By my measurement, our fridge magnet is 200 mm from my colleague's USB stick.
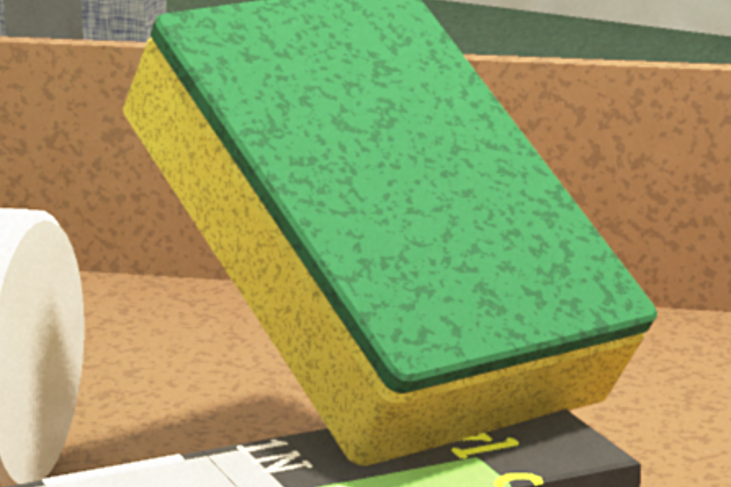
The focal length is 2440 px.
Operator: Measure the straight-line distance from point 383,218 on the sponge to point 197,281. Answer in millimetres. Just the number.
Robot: 223
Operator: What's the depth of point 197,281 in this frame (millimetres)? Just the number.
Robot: 741
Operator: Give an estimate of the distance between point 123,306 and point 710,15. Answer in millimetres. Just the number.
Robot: 3604
